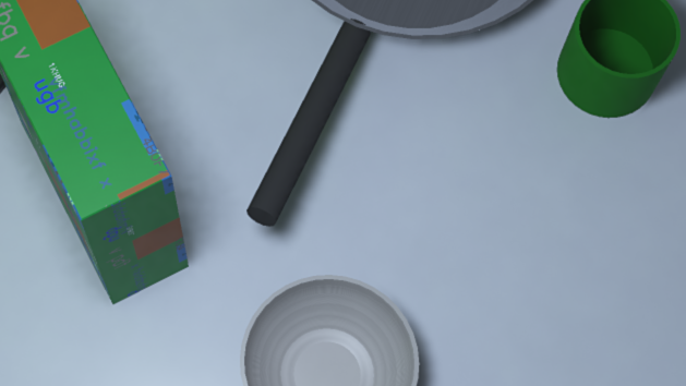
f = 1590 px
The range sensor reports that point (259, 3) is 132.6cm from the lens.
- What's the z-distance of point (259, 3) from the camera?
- 132.6cm
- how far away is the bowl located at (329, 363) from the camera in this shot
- ~122.8cm
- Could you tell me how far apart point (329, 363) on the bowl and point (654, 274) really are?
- ~26.3cm
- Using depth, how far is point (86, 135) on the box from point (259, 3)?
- ~31.8cm
